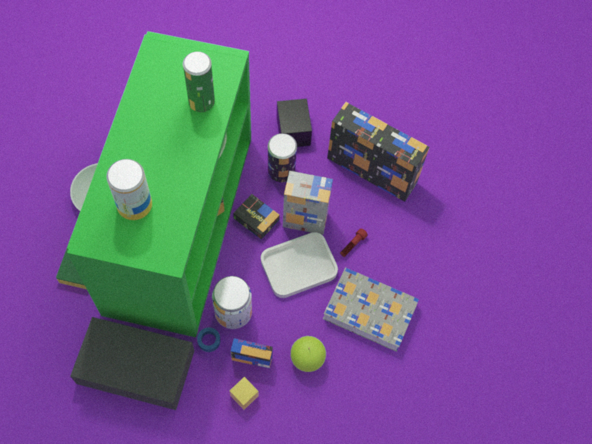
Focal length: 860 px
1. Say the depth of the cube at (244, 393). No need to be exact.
About 6 feet
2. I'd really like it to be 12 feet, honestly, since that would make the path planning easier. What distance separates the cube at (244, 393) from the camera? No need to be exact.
About 6 feet
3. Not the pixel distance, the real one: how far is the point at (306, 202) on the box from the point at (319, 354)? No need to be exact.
About 1 foot
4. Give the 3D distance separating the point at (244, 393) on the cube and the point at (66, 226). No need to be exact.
About 2 feet
